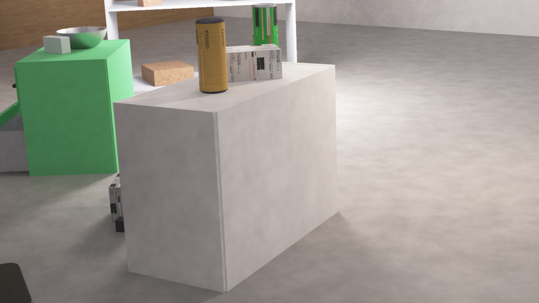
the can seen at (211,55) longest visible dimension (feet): 0.5
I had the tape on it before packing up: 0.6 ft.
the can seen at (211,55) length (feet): 0.6
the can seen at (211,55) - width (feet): 0.2
